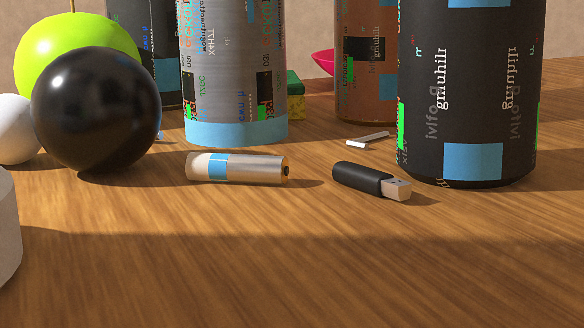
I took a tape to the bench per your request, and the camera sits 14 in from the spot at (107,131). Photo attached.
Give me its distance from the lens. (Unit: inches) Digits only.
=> 14
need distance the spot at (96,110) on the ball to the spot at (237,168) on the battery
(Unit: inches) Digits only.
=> 3
